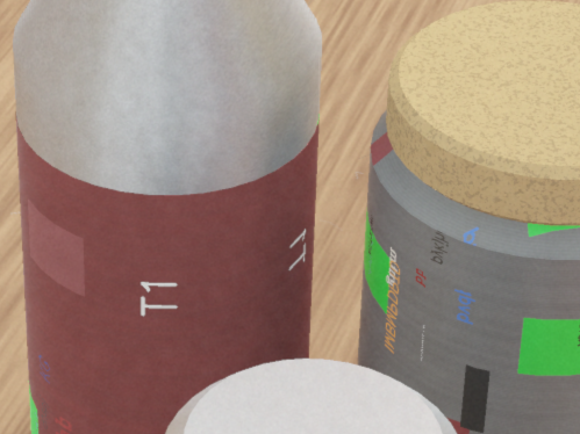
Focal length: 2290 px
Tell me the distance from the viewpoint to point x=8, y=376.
around 0.613m
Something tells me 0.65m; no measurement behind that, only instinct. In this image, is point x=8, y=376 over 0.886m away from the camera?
no
